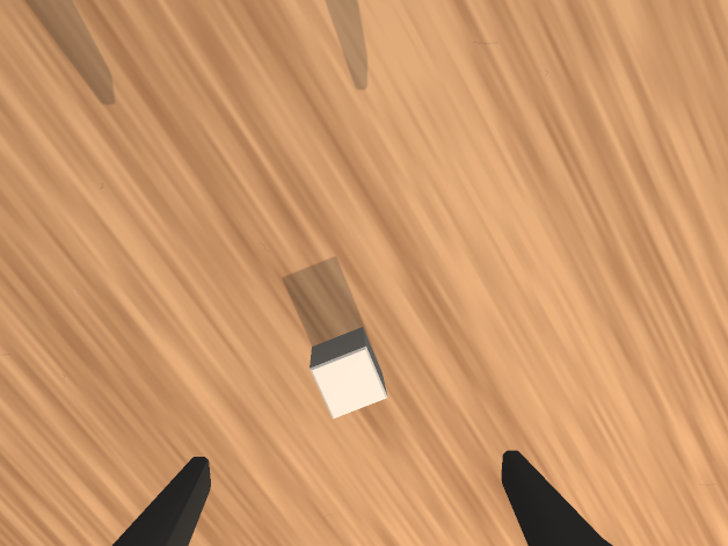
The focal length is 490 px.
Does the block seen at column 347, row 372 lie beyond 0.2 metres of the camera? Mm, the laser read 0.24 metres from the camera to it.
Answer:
Yep
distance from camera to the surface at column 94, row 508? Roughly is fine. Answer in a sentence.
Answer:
That's 0.28 metres.
